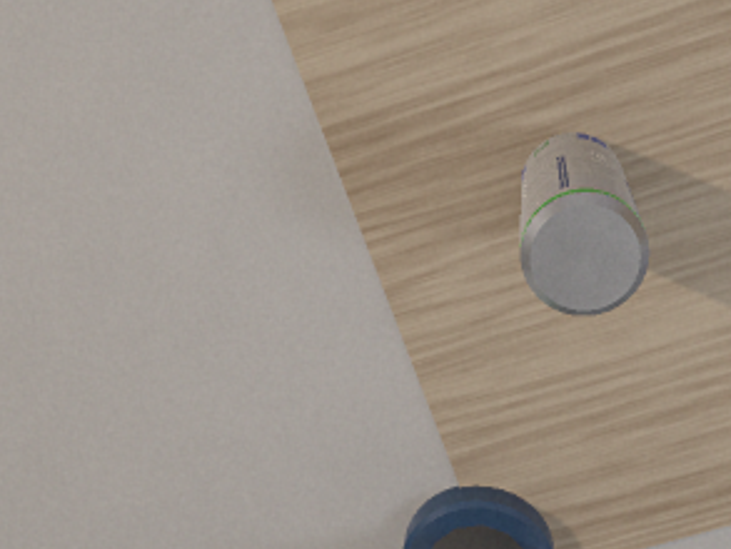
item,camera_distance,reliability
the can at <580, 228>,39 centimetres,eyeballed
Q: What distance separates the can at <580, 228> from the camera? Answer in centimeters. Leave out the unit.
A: 43.2
